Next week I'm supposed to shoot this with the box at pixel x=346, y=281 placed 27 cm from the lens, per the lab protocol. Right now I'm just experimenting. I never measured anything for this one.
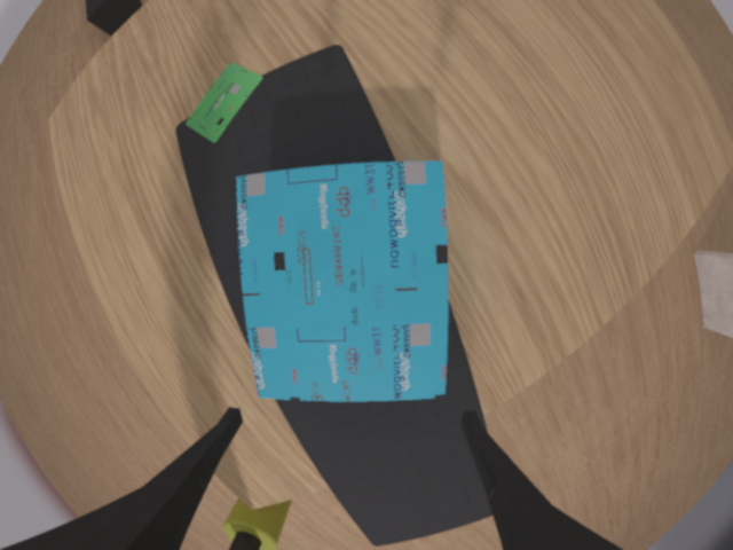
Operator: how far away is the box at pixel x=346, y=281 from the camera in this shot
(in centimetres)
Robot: 20
